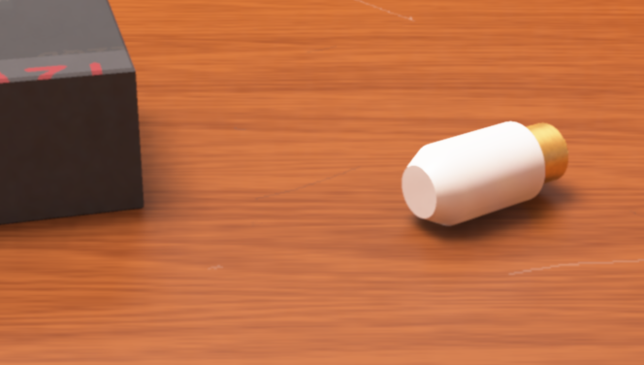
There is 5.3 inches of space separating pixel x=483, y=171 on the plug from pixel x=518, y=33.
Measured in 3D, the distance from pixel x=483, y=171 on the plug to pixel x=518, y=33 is 5.3 inches.
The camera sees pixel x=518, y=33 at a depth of 14.3 inches.
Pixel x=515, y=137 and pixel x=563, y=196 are 0.9 inches apart.
